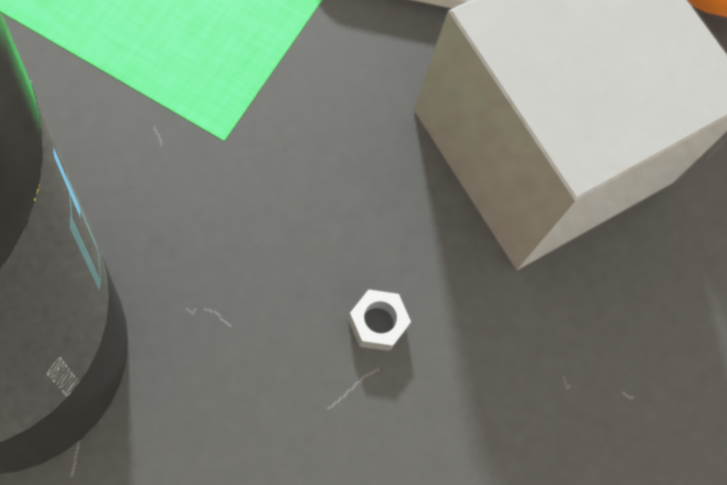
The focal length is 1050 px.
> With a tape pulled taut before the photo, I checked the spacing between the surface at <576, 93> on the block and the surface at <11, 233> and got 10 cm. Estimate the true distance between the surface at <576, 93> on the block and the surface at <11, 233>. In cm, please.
10 cm
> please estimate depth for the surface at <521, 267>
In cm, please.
20 cm
